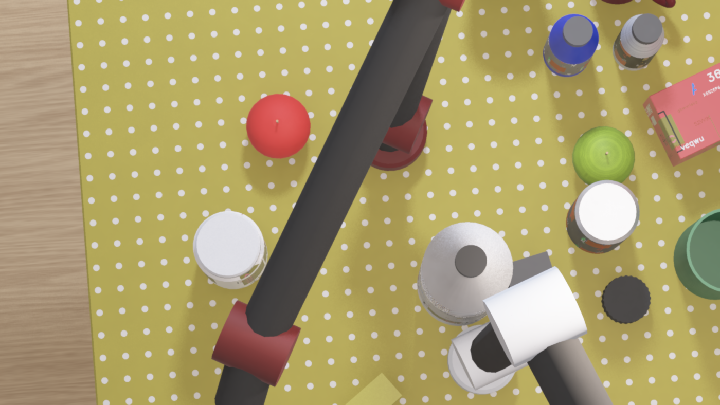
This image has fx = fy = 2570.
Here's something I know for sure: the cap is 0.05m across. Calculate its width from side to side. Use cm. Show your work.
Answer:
Real size: about 5.0 cm (as stated)
Answer: 5.0 cm
